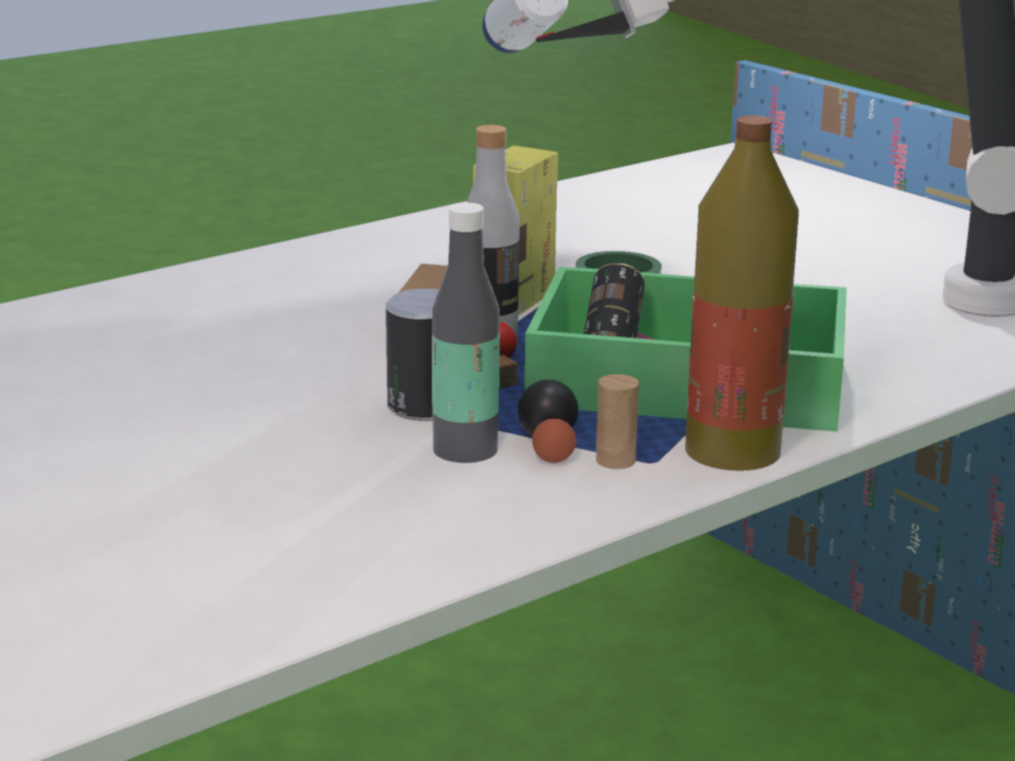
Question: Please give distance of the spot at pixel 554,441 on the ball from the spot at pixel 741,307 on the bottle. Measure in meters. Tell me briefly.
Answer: approx 0.2 m

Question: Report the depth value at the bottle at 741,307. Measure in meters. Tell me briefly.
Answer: Maybe 1.55 m.

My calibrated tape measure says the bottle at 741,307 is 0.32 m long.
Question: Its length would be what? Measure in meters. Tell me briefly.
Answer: It's 0.32 m, as stated.

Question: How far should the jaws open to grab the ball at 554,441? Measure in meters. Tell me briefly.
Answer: 0.04 m wide.

